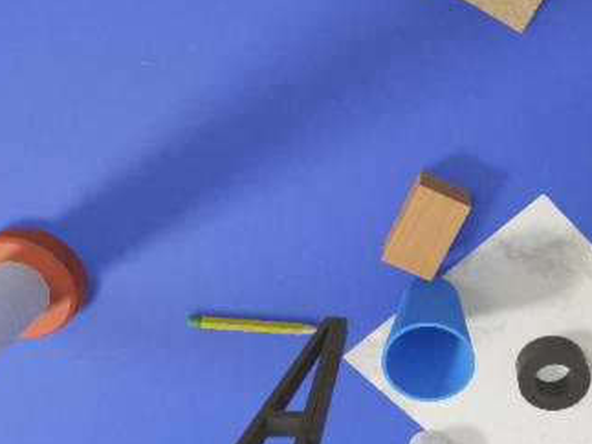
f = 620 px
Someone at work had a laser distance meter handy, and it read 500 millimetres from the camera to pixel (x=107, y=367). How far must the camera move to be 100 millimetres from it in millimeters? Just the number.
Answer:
400
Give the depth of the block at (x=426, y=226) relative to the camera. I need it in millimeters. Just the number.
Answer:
371
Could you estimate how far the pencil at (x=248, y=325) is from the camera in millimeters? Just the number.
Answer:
450
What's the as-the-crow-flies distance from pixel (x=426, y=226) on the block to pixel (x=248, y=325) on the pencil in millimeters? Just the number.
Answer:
147
